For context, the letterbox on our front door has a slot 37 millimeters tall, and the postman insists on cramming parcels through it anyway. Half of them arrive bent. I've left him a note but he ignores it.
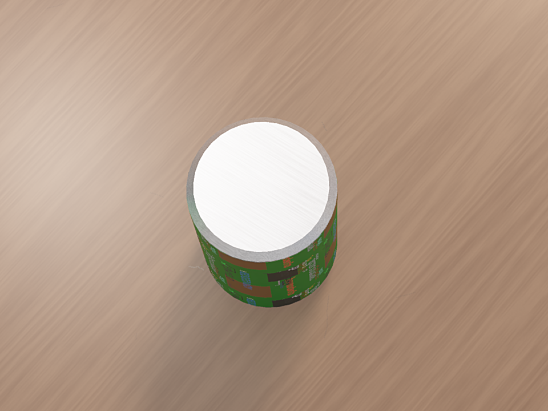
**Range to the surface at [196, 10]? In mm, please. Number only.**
879

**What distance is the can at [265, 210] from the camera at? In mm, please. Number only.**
729

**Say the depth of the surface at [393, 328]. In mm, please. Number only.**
822

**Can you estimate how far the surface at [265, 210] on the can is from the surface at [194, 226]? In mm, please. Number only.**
37

